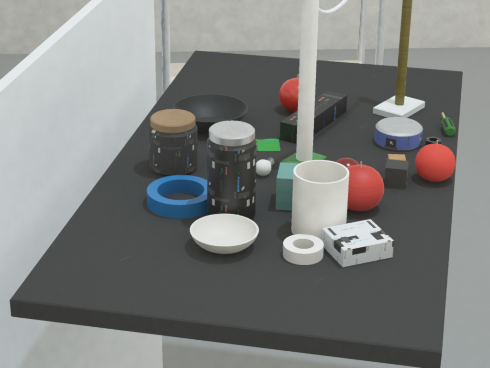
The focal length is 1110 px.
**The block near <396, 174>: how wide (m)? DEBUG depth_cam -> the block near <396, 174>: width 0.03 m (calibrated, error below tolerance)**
0.03 m

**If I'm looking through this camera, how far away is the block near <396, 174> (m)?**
1.53 m

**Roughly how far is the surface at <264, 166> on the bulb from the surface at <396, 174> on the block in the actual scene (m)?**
0.18 m

